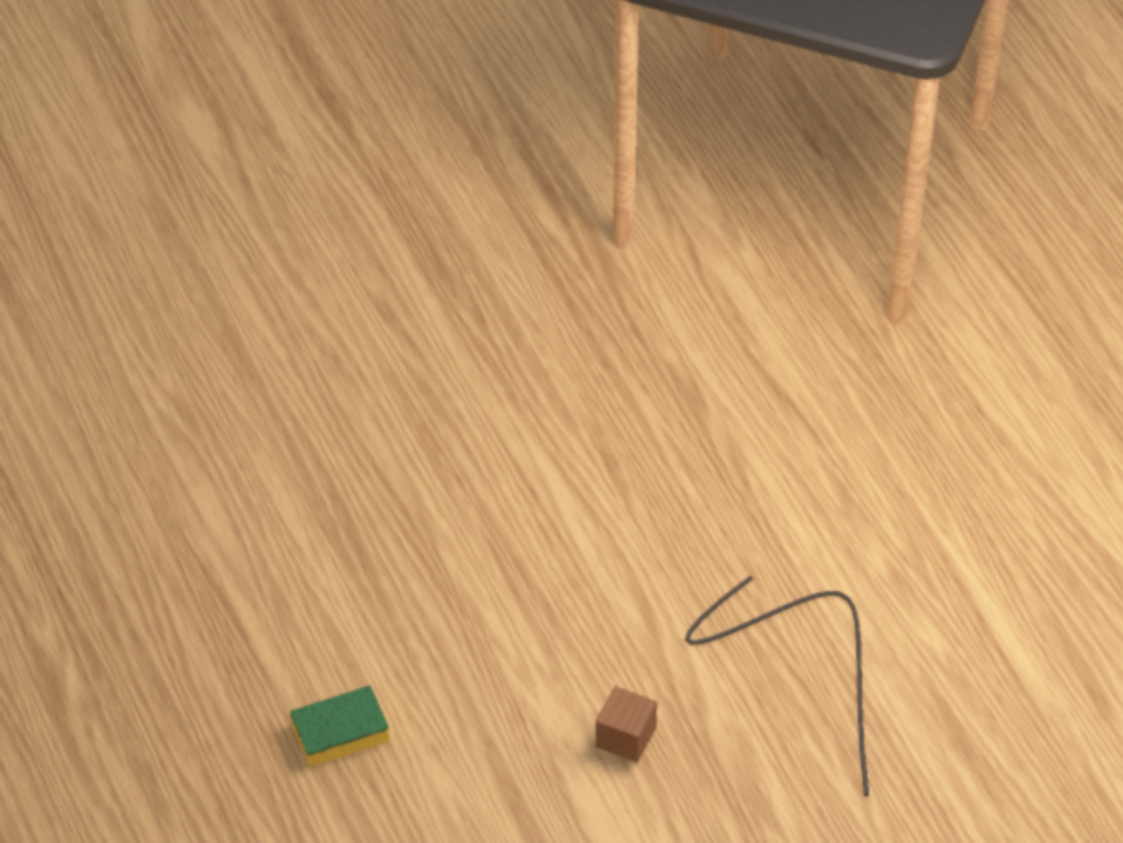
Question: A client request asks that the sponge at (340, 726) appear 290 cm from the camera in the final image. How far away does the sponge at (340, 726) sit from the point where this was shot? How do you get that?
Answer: Real size ≈ 7.3 cm
Opposite edges: (331, 697), (349, 754)
Size in pixels = √((349 - 331)² + (754 - 697)²) = 60 px
Focal length ≈ 3030 px
Distance = focal length × real size / size in pixels = 3030 × 7.3 / 60 = 368.6 cm
